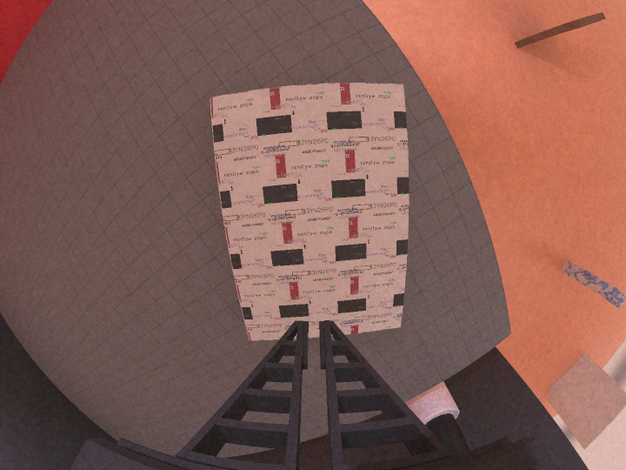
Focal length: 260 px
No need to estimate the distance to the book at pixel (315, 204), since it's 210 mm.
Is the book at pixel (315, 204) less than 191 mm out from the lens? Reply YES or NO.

NO

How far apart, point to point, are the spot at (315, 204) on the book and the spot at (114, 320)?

330 mm

